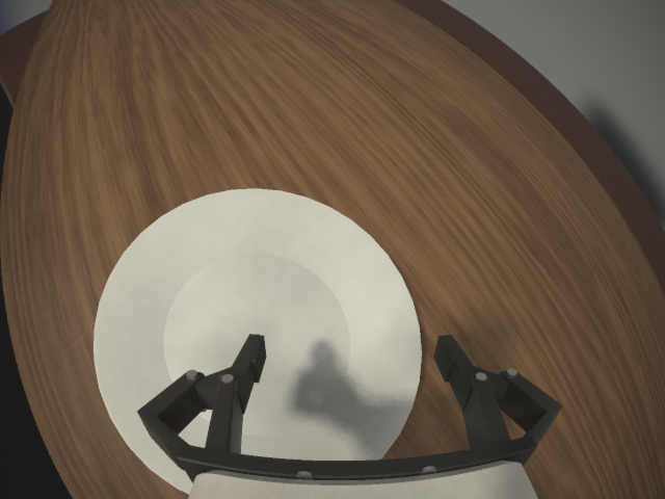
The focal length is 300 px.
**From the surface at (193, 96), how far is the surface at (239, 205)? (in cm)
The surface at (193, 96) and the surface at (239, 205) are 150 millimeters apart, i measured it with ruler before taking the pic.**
I get 15 cm.

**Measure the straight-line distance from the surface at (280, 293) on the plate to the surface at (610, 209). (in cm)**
It comes to 53.8 cm.

